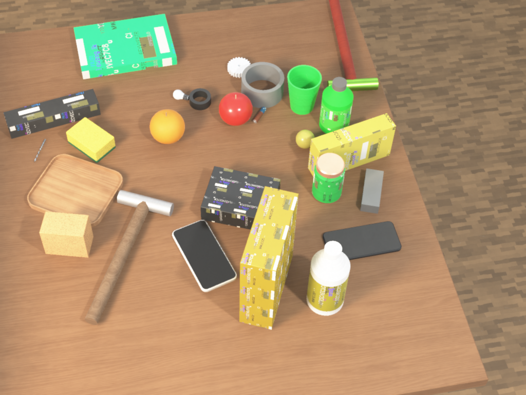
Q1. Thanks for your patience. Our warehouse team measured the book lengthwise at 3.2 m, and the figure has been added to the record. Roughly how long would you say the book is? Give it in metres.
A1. 3.2 m can't be right. It looks like about 0.21 m.

